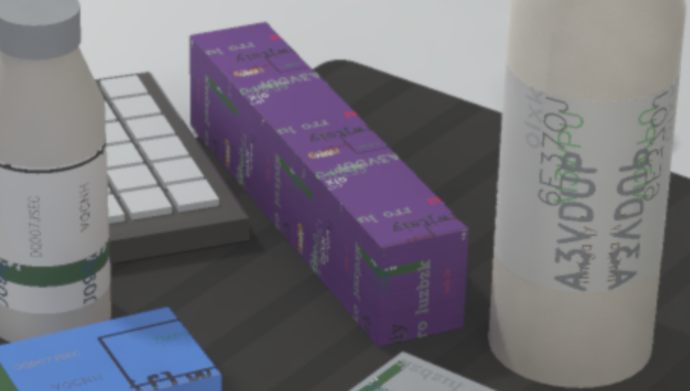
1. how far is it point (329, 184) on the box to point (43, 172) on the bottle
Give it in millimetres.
About 115 mm
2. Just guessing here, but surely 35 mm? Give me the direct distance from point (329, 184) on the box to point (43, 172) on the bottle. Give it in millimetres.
About 115 mm
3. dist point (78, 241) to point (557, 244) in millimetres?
About 170 mm
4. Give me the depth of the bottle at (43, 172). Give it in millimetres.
About 888 mm
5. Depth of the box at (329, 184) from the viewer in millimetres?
About 945 mm
